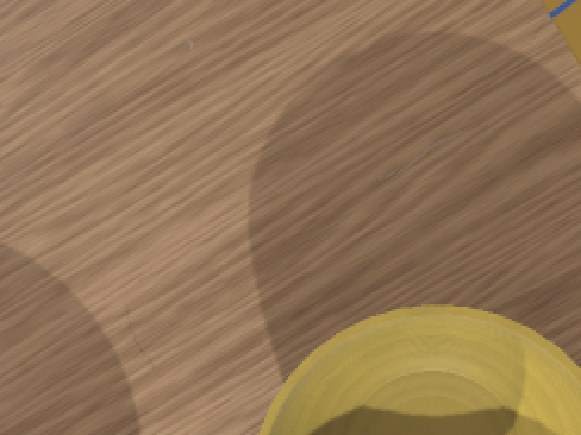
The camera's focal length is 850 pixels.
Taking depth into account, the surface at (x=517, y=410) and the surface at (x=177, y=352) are 13 cm apart.
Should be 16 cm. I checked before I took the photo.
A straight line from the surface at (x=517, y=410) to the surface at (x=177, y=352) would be 16 cm long.
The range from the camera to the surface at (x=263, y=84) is 40 cm.
